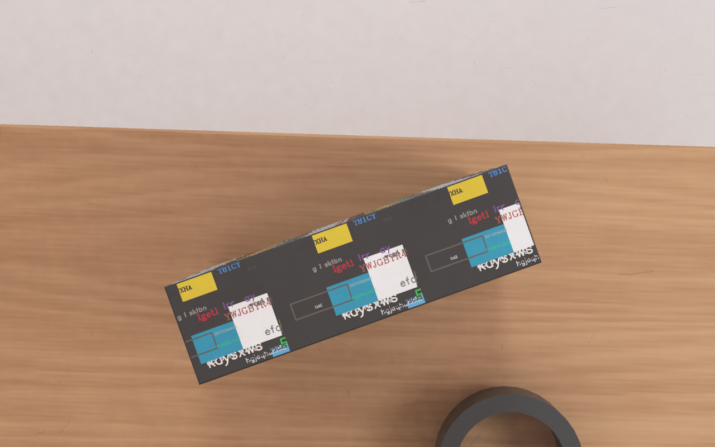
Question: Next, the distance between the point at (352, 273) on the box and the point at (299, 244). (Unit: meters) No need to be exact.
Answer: 0.03 metres

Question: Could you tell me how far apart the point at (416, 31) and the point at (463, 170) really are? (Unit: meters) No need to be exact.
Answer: 0.74 metres

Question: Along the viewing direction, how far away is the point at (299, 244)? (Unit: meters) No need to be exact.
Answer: 0.86 metres

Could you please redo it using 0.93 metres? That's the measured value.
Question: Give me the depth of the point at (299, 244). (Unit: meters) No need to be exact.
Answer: 0.93 metres

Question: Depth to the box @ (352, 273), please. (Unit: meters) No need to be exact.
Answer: 0.93 metres

